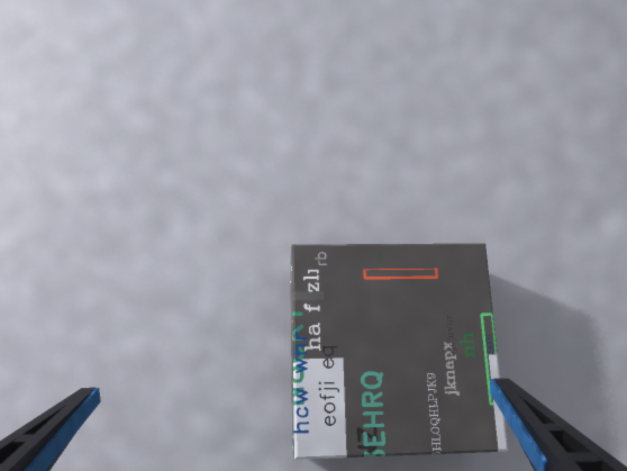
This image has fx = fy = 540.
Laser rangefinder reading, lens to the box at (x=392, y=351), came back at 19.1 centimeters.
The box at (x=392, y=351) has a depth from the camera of 19.1 centimeters.
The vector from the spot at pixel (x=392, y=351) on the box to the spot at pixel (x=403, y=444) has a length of 3.2 centimeters.
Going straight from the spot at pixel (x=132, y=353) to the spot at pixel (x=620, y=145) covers 24 centimeters.
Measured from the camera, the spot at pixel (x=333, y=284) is 19.6 centimeters away.
